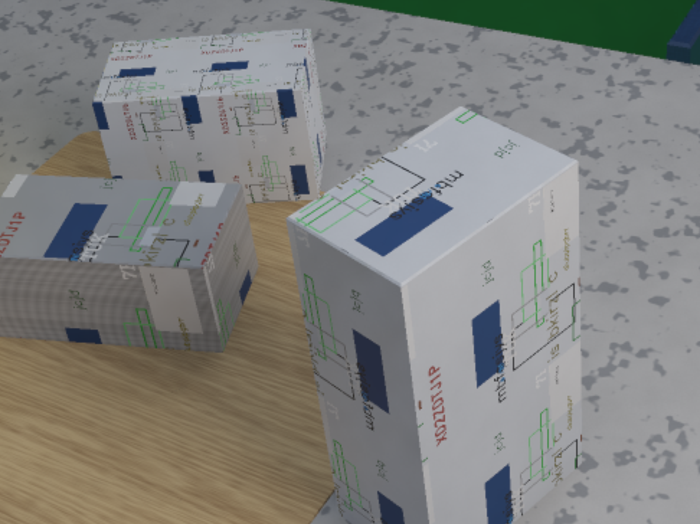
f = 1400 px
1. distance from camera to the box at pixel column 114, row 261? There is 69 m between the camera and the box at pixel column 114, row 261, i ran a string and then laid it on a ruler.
That 69 m doesn't fit this picture. I'd estimate 68.7 cm.
